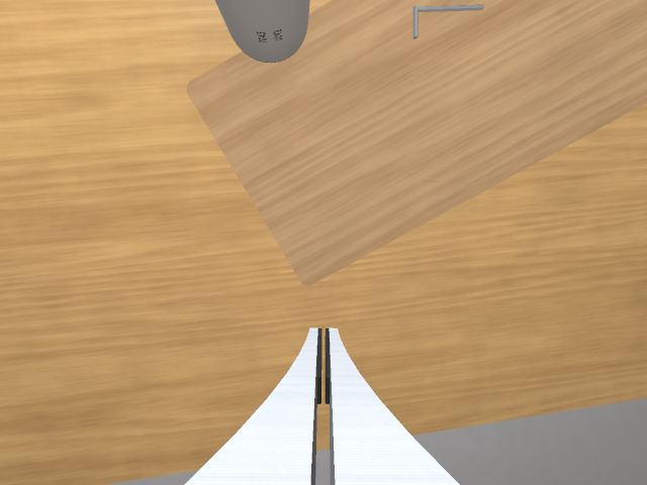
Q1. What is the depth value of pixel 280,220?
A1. approx. 10.7 inches

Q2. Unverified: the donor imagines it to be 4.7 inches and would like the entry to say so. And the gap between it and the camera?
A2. approx. 10.7 inches

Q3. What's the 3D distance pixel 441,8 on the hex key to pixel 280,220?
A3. approx. 9 inches

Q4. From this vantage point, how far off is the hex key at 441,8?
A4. approx. 9.5 inches

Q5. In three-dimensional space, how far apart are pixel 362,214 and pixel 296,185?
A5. approx. 2.7 inches

